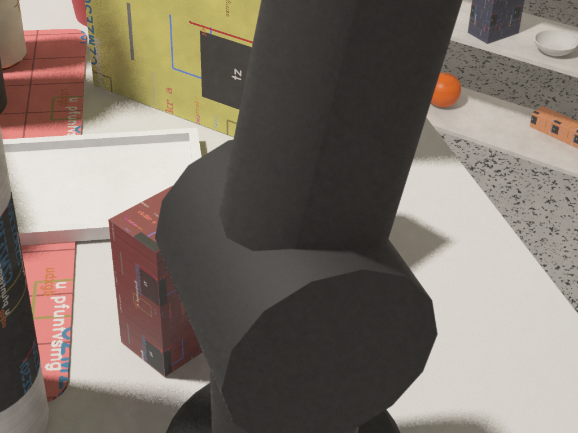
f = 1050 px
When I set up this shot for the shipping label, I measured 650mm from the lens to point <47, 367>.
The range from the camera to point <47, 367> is 650mm.
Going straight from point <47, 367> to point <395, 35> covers 366mm.
